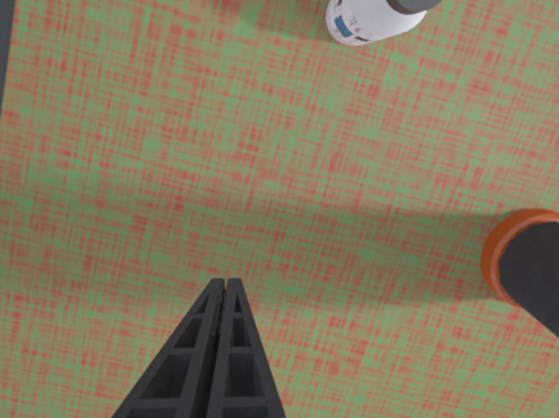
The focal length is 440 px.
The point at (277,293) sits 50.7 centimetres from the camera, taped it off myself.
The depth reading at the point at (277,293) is 50.7 centimetres.
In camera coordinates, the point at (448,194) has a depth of 48.9 centimetres.
